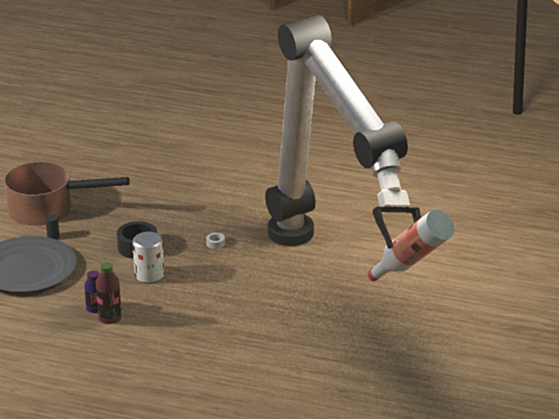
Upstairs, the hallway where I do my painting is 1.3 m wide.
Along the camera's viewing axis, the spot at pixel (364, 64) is 6.51 m out.
